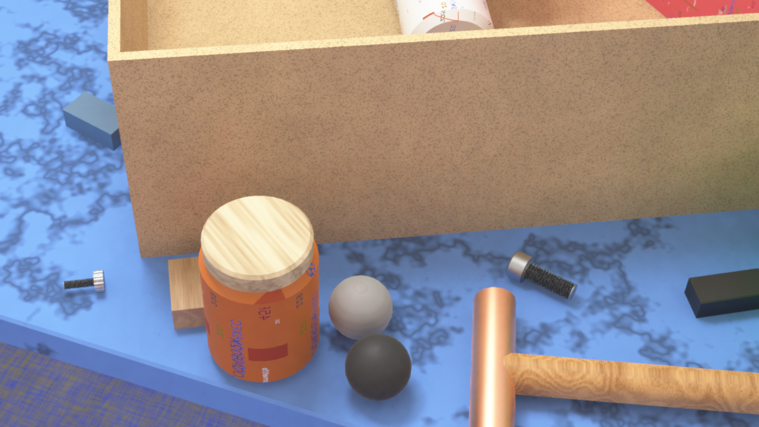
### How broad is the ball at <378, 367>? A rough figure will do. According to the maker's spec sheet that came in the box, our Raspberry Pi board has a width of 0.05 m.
around 0.04 m

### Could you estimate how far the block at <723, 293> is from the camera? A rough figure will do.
around 0.81 m

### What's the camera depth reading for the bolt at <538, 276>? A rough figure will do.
around 0.82 m

